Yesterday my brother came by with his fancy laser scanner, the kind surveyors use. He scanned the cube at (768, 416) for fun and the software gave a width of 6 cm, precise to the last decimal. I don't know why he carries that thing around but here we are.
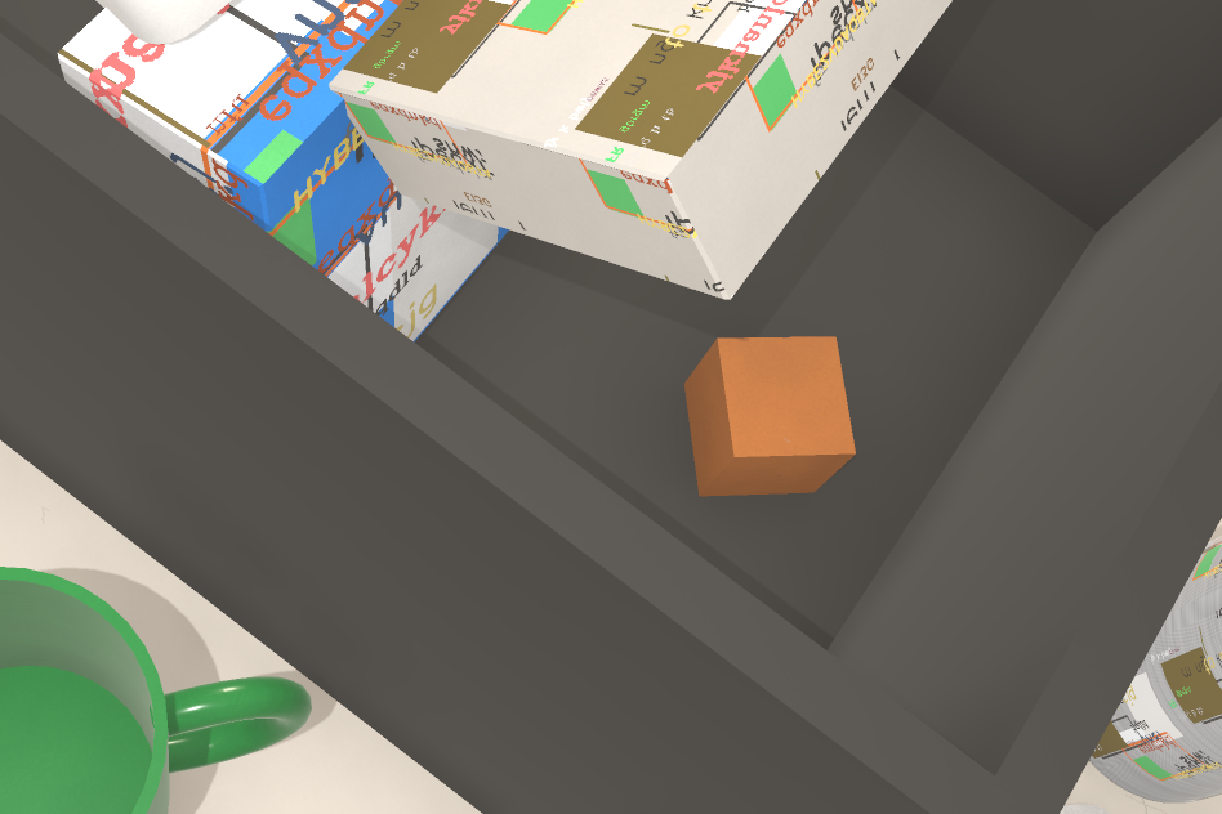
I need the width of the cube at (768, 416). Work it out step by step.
Physical size ~ 6.0 cm (as stated)
No estimate is needed, so the answer is 6.0 cm.
